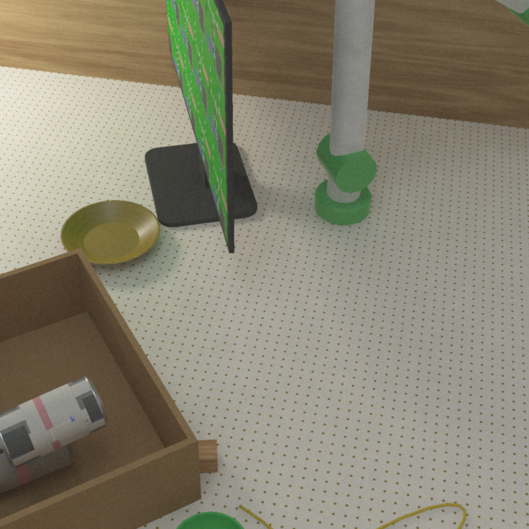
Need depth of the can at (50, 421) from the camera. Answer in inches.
41.8 in

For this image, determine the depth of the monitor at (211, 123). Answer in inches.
52.2 in

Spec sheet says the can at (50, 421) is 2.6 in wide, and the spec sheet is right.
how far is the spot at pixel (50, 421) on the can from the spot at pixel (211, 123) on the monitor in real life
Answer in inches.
19.8 in

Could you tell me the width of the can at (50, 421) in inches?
2.6 in

